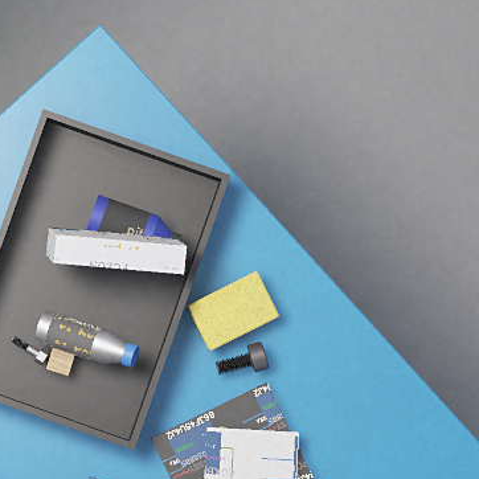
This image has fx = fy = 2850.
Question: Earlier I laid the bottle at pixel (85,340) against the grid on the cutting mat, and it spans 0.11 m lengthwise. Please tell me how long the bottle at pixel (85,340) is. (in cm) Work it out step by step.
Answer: True size ≈ 11.0 cm, as given
So the length is 11.0 cm.
